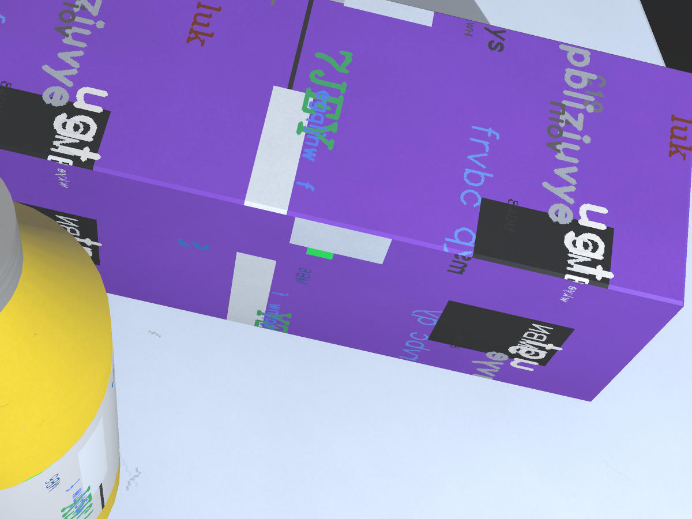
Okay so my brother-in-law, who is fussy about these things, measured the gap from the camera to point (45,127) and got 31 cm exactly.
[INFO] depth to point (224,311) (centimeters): 37
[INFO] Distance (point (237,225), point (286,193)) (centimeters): 2
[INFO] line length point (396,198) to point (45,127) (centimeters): 9
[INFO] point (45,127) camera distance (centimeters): 31
